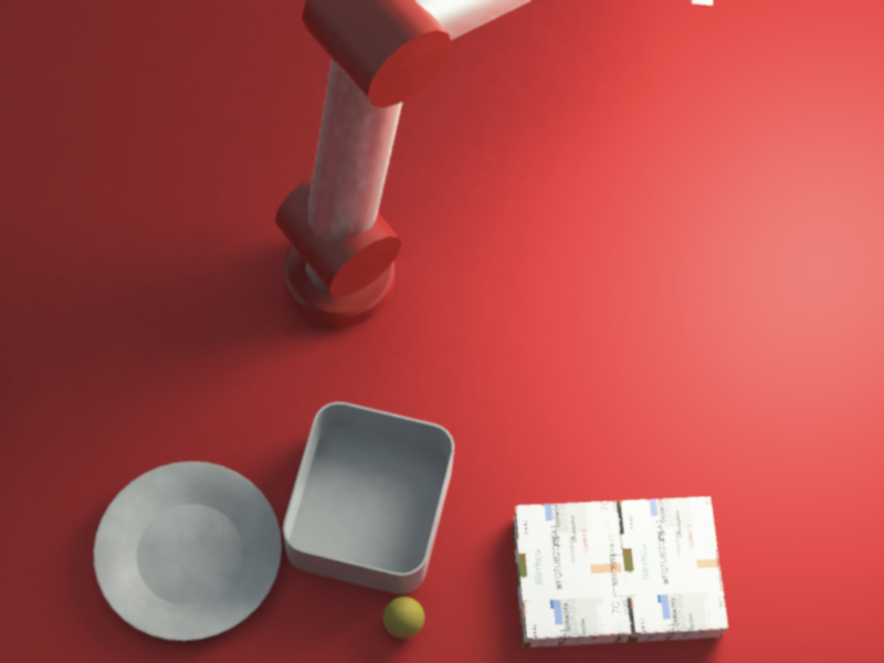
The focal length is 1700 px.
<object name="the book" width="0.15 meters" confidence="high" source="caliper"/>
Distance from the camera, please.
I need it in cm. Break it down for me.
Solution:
Real size = 15.0 cm, as given
Endpoints: (616, 501), (623, 641)
Size in pixels = √((623 - 616)² + (641 - 501)²) = 140 px
Depth = focal length × real size / size in pixels = 1700 × 15.0 / 140 = 182.1 cm
